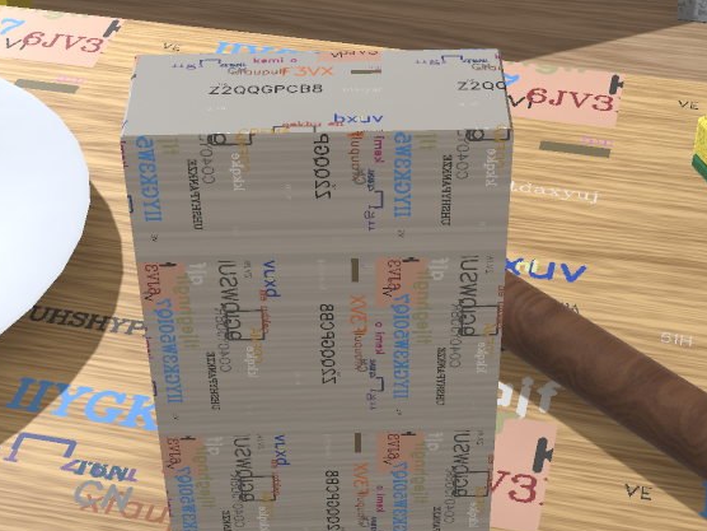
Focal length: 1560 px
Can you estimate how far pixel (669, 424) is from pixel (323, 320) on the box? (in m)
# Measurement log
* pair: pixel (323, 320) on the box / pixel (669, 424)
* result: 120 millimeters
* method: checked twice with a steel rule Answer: 0.12 metres.
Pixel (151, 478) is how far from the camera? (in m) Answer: 0.394 metres.
